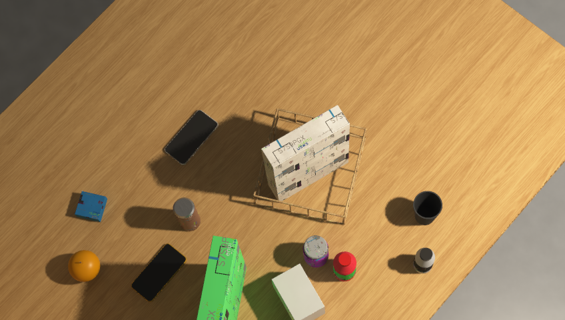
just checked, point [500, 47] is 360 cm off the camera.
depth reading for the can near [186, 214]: 331 cm
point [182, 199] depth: 332 cm
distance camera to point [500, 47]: 360 cm
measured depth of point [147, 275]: 341 cm
